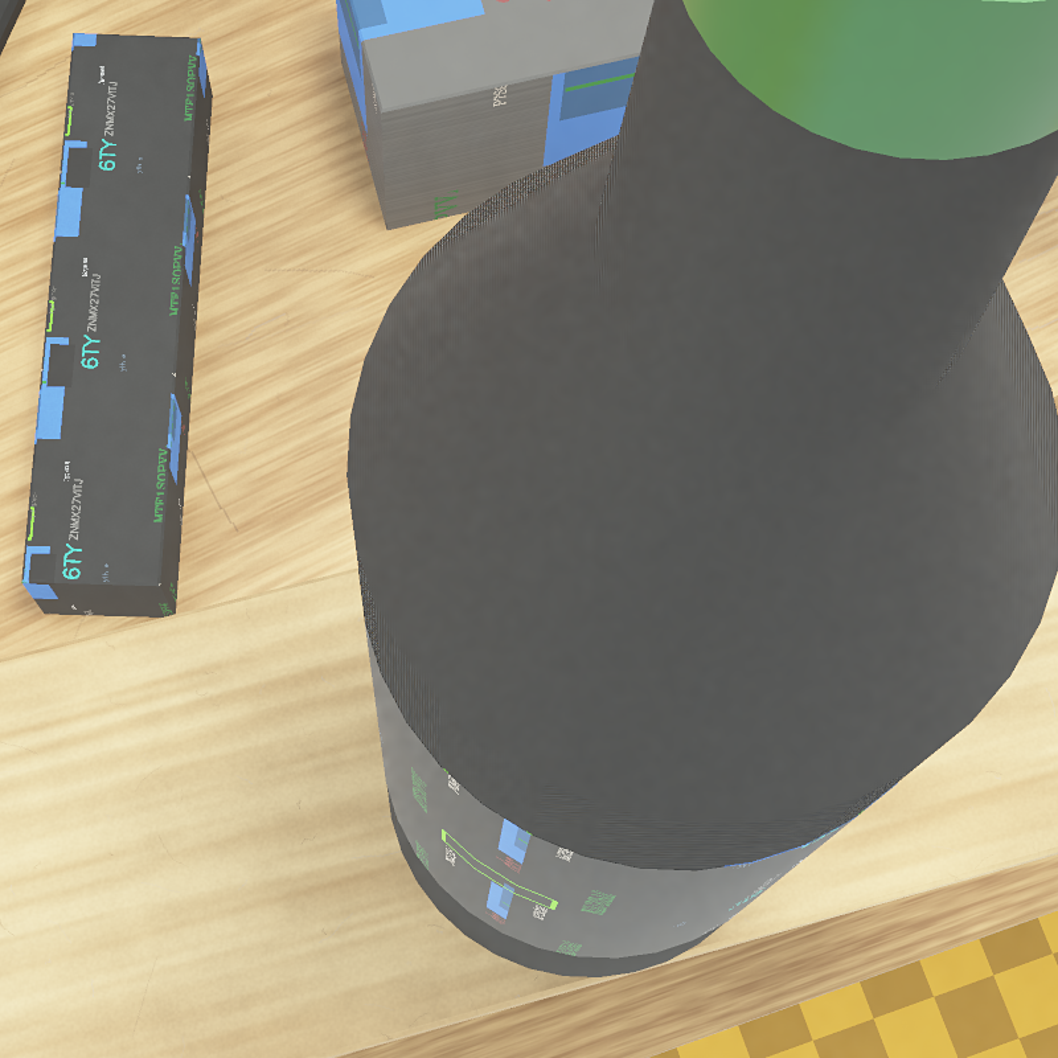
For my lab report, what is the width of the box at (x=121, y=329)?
roughly 45 millimetres
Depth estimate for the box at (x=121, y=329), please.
roughly 632 millimetres
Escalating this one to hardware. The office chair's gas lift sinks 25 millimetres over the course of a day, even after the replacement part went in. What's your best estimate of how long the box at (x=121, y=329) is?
roughly 186 millimetres
